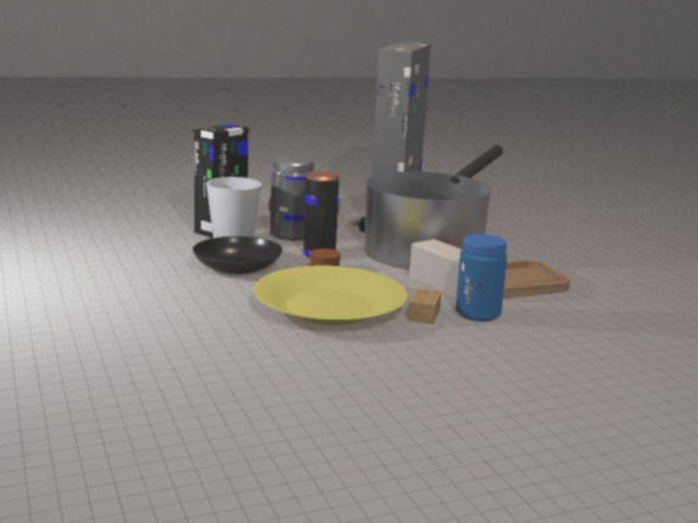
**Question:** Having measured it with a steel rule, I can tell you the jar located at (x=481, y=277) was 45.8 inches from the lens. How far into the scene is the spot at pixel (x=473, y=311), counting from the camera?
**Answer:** 46.5 inches

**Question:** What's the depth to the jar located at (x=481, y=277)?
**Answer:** 45.8 inches

